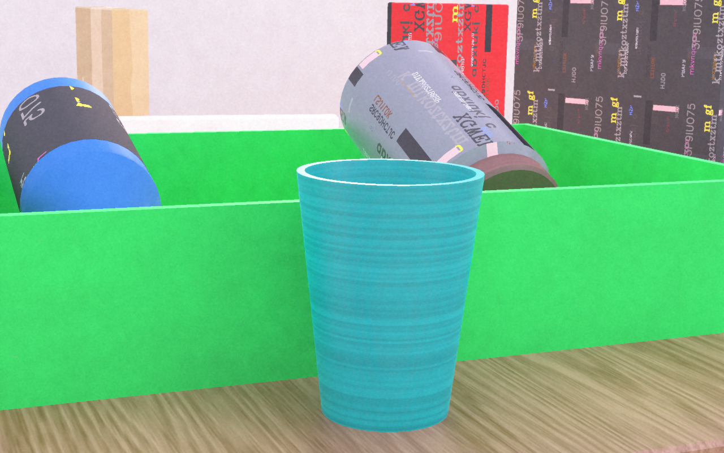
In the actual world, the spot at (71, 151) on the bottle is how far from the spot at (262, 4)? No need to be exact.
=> I get 365 centimetres.
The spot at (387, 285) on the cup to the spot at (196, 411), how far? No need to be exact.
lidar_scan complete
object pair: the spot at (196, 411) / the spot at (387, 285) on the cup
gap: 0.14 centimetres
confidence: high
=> That 0.14 centimetres doesn't fit this picture. I'd estimate 10 centimetres.
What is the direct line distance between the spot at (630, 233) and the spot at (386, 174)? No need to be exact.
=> roughly 14 centimetres
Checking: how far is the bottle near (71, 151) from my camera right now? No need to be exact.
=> 54 centimetres.
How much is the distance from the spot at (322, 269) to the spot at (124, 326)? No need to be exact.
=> Somewhere around 9 centimetres.
